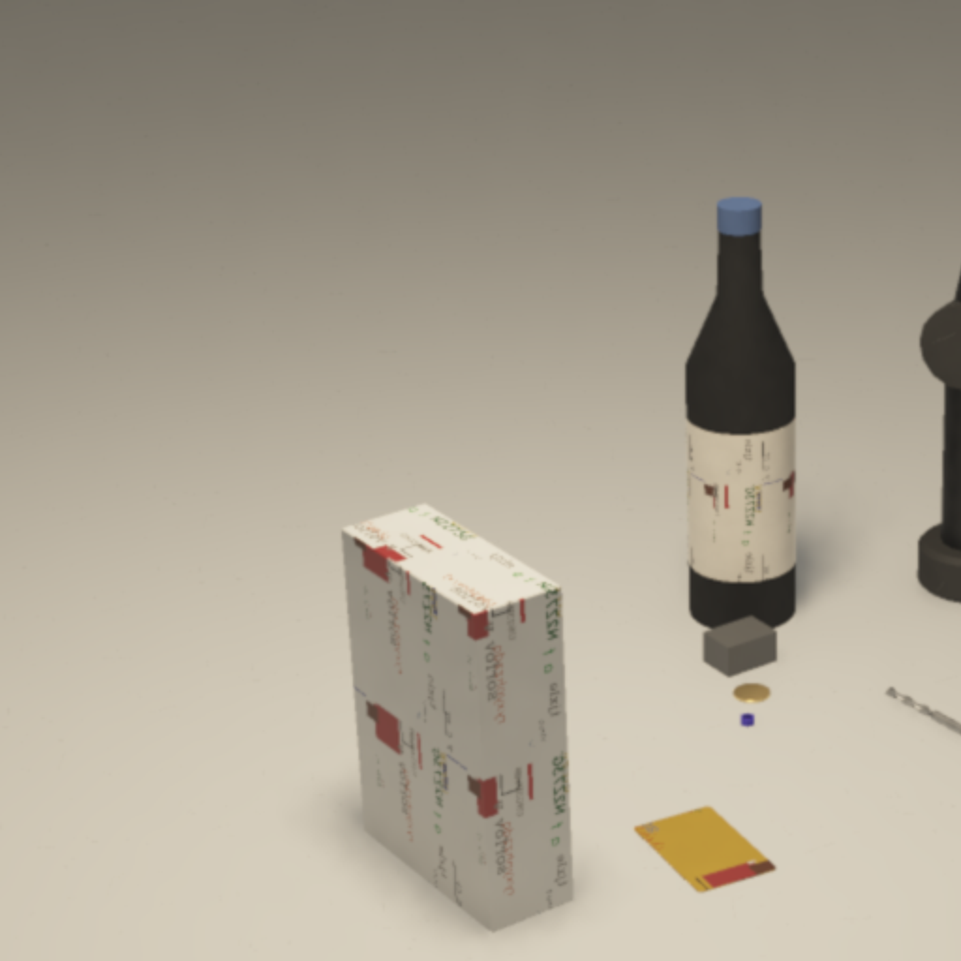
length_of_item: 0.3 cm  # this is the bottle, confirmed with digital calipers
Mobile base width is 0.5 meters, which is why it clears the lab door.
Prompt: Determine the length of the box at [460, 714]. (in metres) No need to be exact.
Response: 0.2 meters

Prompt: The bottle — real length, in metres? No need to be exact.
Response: Roughly 0.3 meters. The 0.3 cm figure must have the wrong number or unit.

